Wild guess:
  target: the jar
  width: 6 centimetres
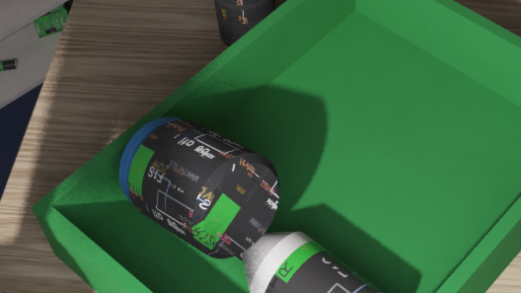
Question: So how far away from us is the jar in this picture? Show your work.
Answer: True size ≈ 8.2 cm
Edges: (174, 233), (222, 136)
Apparent size = √((222 − 174)² + (233 − 136)²) = 108 px
Focal length ≈ 920 px
Distance from the camera = focal length × true size / apparent size = 920 × 8.2 / 108 = 69.9 cm
